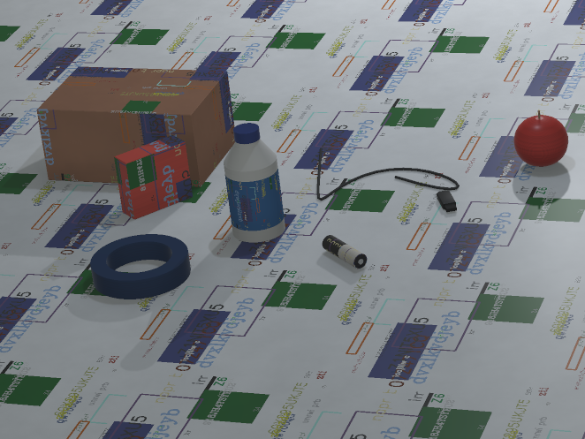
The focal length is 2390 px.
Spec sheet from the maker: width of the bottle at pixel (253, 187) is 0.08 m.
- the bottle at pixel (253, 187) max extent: 0.18 m.
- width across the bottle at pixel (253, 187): 0.08 m.
